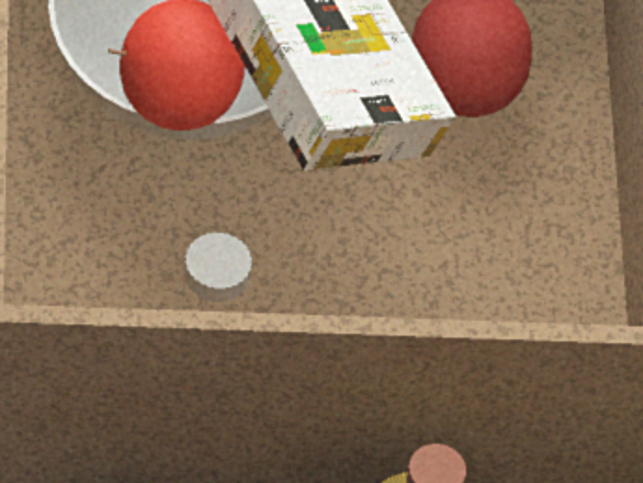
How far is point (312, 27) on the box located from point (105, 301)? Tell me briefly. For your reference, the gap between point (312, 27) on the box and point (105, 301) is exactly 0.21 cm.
That 0.21 cm doesn't fit this picture. I'd estimate 0.21 meters.

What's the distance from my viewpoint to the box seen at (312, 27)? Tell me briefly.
It's 2.57 meters away.

